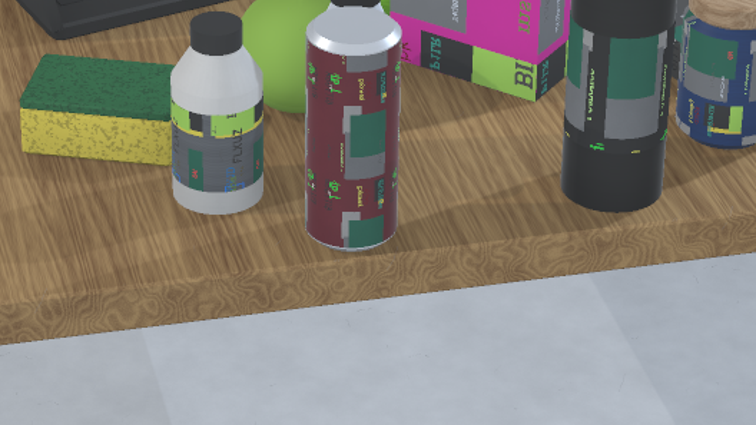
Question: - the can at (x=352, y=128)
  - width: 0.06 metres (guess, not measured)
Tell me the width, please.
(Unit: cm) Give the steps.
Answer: Depth: about 157.1 cm
Edge pixels: (305, 127), (398, 129)
Span in pixels = sqrt((398 - 305)^2 + (129 - 127)^2) = 93 px
Focal length: about 2810 px
True span = depth * span in pixels / focal length = 157.1 * 93 / 2810 = 5.2 cm
